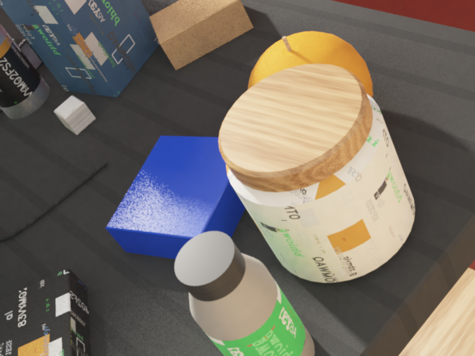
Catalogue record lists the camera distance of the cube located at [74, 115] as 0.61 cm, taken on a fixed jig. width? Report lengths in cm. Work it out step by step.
0.61 cm can't be right, so I'll go by the picture.
Depth ≈ 60.6 cm
Opposite edges: (63, 124), (85, 105)
Span in pixels = √((85 − 63)² + (124 − 105)²) = 29 px
Focal length ≈ 730 px
Real span = depth × span in pixels ÷ focal length = 60.6 × 29 ÷ 730 = 2.4 cm
